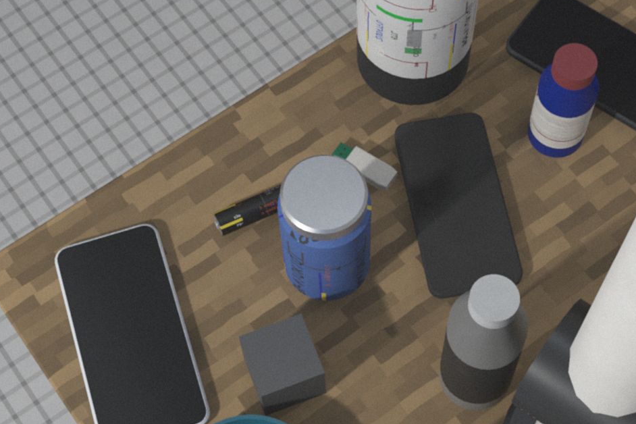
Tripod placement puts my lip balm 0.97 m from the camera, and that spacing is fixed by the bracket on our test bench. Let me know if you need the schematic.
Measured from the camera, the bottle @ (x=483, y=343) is 0.82 m away.
